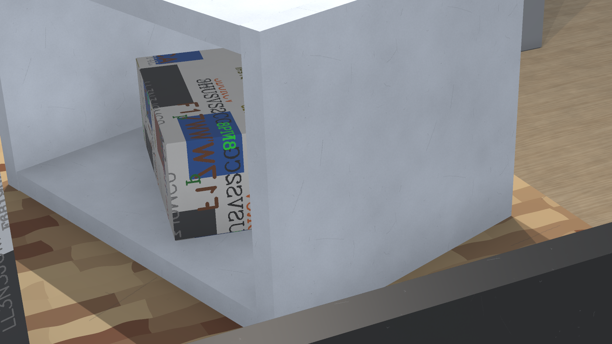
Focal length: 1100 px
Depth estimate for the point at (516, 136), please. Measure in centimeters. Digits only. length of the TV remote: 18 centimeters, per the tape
282.7

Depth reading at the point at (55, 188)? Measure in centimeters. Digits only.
73

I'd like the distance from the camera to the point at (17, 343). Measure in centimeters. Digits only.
54.1

